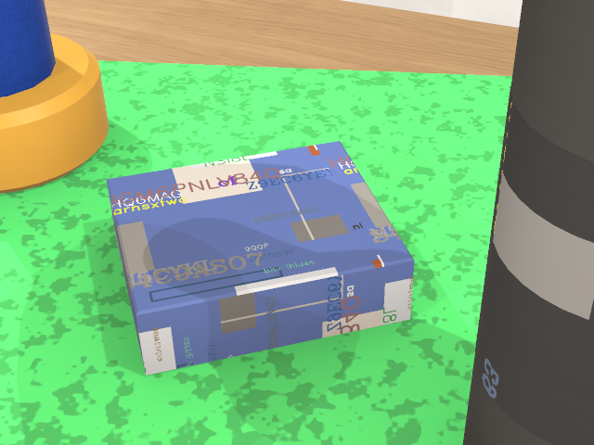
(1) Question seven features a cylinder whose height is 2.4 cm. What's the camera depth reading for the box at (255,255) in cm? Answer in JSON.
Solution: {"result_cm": 29.2}
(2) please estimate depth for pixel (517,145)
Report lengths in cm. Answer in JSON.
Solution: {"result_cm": 18.7}
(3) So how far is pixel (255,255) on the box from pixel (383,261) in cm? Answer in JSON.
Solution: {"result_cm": 4}
